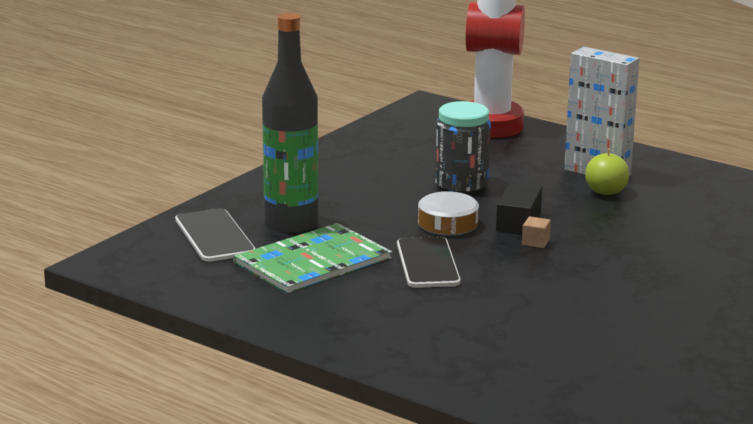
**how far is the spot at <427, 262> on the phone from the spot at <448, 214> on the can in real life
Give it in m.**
approx 0.11 m

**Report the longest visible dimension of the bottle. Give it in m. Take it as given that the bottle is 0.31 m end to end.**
0.31 m end to end.

